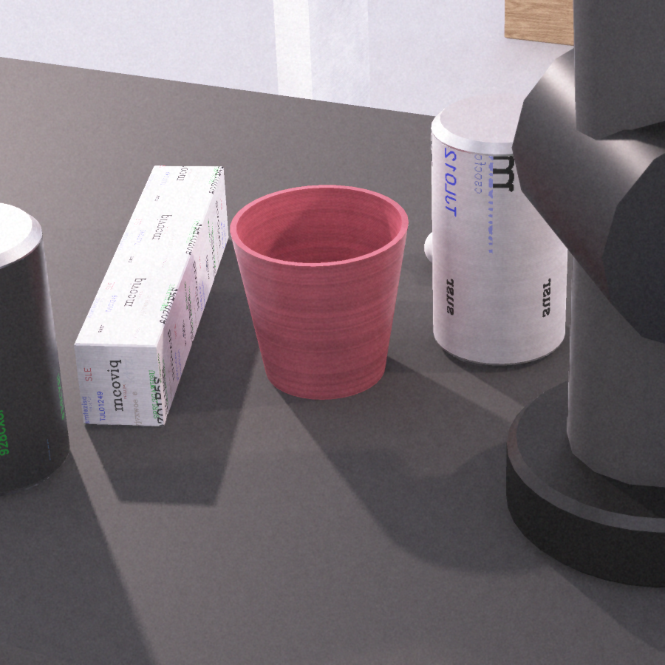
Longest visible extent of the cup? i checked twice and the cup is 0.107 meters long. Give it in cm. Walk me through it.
Actual size = 10.7 cm (as stated)
So the length is 10.7 cm.
